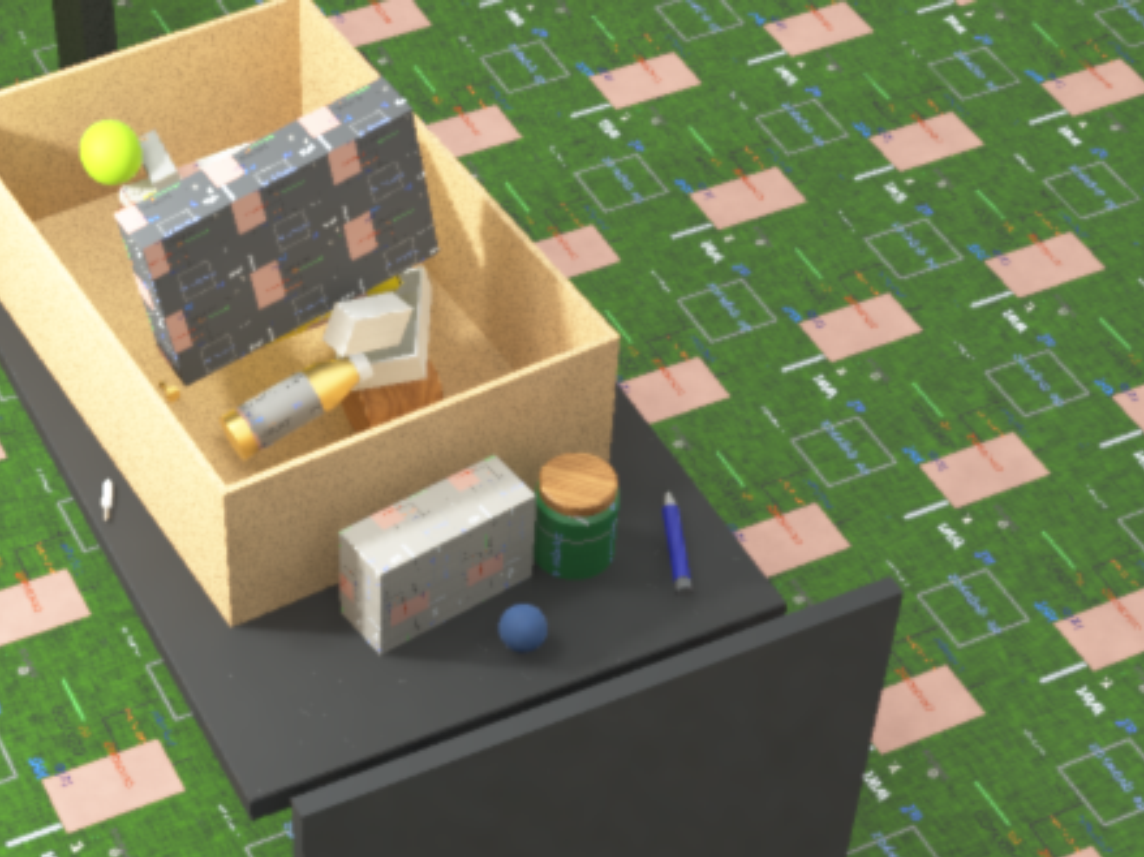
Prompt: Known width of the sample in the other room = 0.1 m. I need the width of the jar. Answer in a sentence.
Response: The physical width of the jar comes out to 0.07 m.

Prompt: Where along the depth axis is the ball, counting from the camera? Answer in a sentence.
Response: The camera is separated from the ball by 2.34 m.

